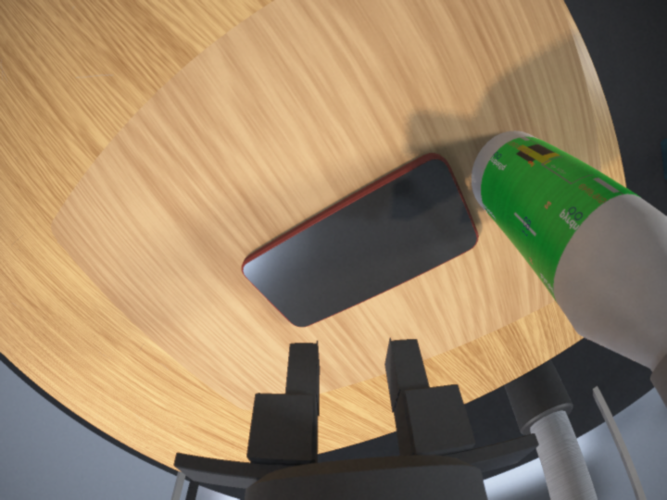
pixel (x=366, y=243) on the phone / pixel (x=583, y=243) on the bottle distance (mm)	126
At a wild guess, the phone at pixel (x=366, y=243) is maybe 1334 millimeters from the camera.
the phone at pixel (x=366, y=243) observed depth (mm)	191
